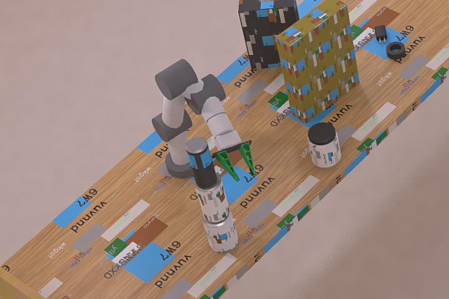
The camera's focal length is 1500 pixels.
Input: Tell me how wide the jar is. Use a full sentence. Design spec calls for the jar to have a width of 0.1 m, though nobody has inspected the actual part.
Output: The true width of the jar is 0.08 m.
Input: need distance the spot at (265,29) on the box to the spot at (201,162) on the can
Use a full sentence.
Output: The straight-line distance between the spot at (265,29) on the box and the spot at (201,162) on the can is 0.68 m.
